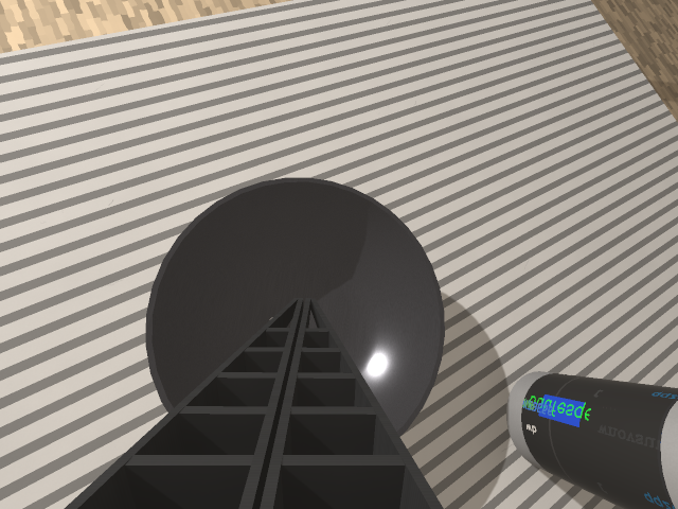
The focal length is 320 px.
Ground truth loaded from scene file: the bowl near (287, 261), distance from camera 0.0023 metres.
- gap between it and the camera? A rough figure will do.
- I think there's been a mix-up: it looks like 0.22 metres, not 0.0023 metres.
